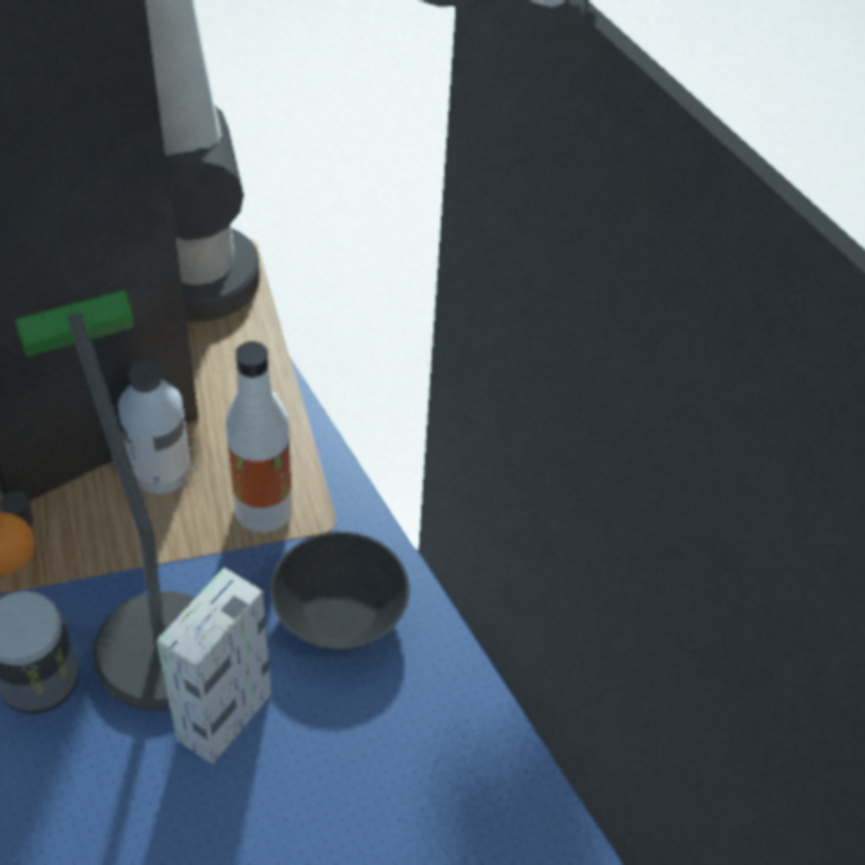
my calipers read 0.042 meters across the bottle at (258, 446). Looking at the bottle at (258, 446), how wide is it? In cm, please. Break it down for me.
Actual span = 4.2 cm (your figure)
There's nothing to calculate: the width is 4.2 cm.
